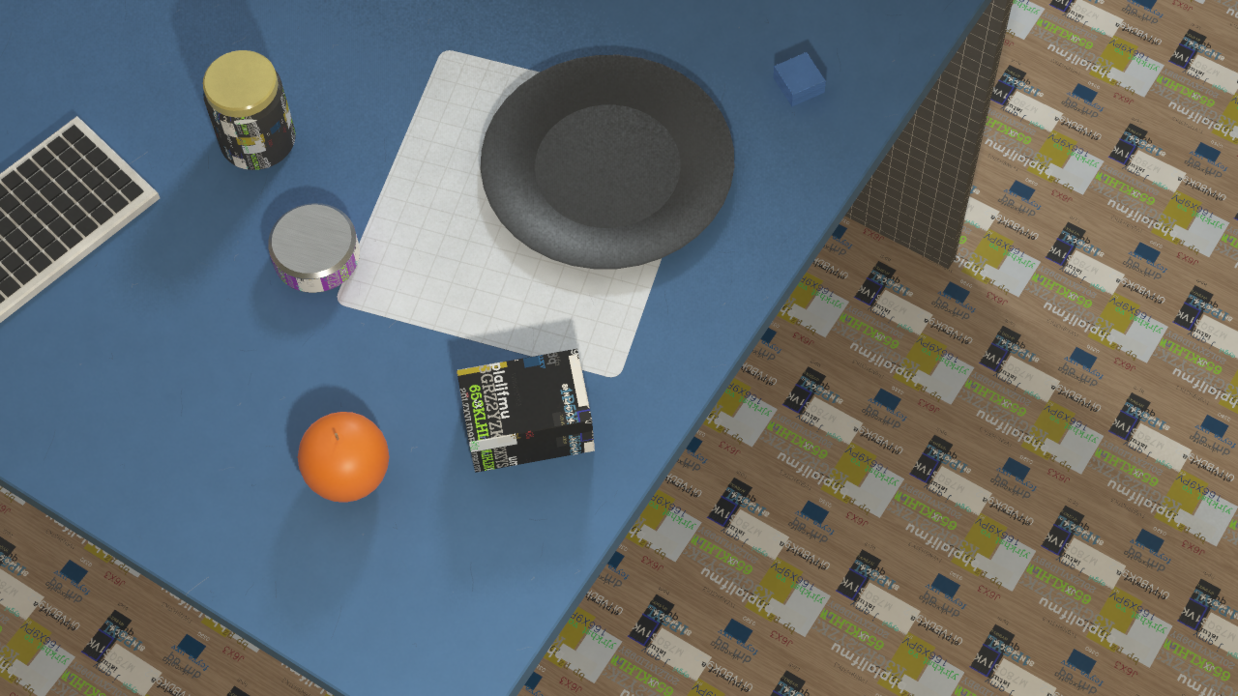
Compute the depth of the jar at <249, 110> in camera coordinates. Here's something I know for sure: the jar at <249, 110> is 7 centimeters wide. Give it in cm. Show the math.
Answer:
Real size ≈ 7.0 cm (given)
Endpoints: (212, 122), (285, 97)
Size in the image = √((285 - 212)² + (122 - 97)²) = 77 px
Focal length ≈ 2180 px
Distance from the camera = focal length × real size / size in the image = 2180 × 7.0 / 77 = 198.2 cm
